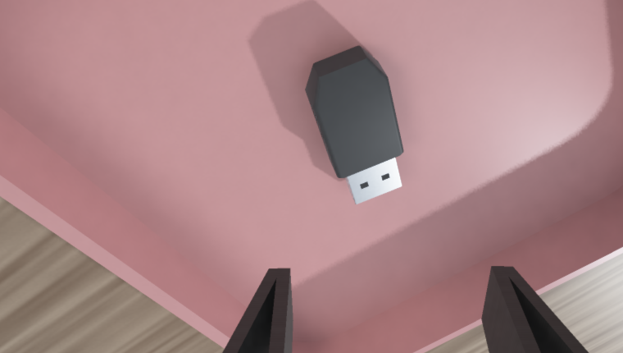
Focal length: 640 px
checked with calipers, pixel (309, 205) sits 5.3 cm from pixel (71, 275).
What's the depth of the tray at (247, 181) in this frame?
Roughly 12.8 cm
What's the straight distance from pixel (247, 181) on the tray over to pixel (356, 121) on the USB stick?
Roughly 2.7 cm
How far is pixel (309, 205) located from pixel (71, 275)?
5.3 cm
